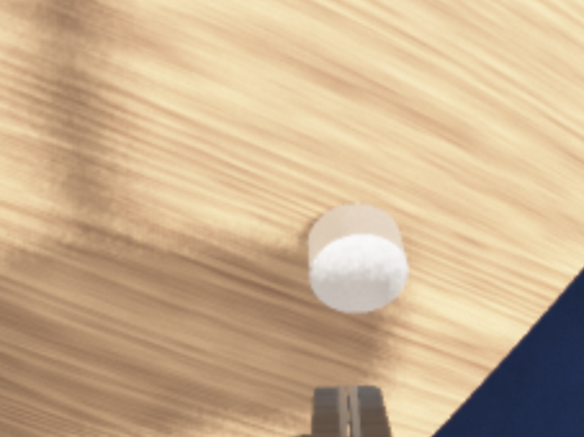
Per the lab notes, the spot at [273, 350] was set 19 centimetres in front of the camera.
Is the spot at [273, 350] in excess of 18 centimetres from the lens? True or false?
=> true
